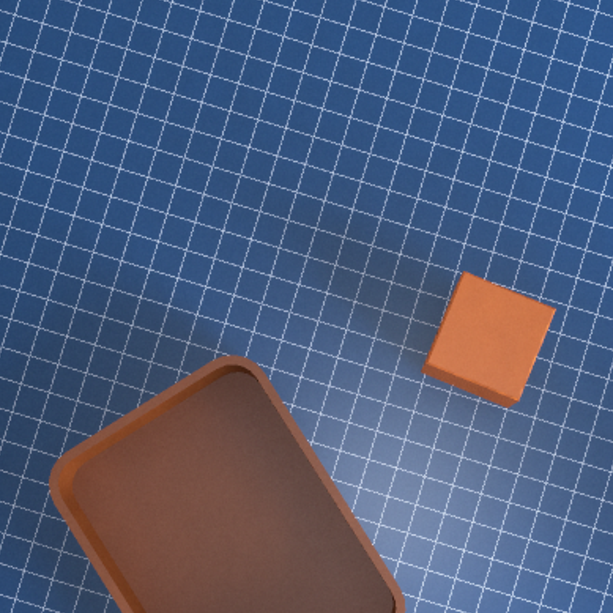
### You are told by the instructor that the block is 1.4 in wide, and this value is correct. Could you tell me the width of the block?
1.4 in

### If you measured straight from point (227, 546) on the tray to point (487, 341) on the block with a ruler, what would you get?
4.9 in

